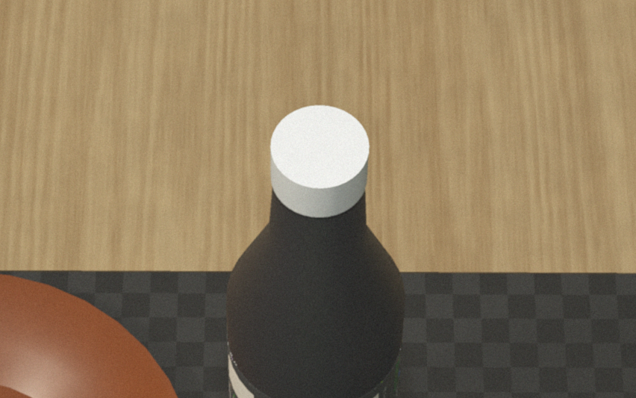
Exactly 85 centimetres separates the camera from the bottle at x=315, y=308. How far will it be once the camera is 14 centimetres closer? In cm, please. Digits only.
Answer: 71
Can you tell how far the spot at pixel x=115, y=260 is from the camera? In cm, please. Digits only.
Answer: 207.7
